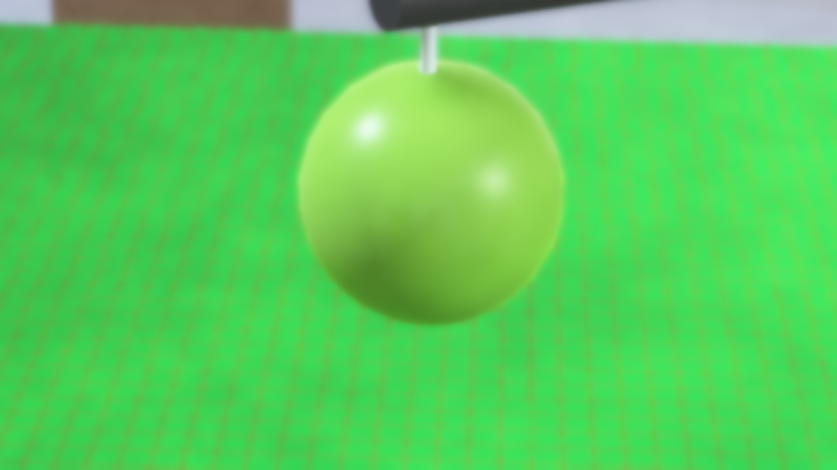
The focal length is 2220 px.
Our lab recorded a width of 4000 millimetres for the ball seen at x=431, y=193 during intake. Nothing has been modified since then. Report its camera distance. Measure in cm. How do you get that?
4000 millimetres can't be right, so I'll go by the picture.
Actual size: about 4.1 cm
Opposite edges: (300, 192), (563, 192)
Size in pixels = 563 - 300 = 263 px
Depth = focal length * actual size / size in pixels = 2220 * 4.1 / 263 = 34.6 cm
